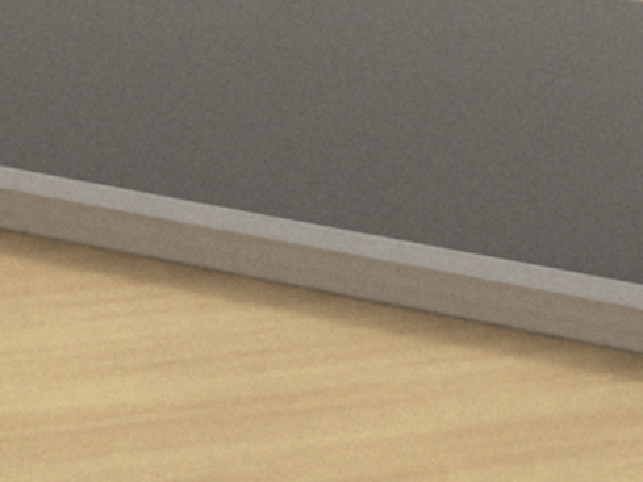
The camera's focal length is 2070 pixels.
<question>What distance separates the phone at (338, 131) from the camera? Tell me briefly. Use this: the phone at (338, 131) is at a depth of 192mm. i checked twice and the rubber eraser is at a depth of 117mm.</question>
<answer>The phone at (338, 131) has a depth from the camera of 192mm.</answer>
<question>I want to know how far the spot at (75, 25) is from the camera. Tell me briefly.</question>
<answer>The depth of the spot at (75, 25) is 210mm.</answer>
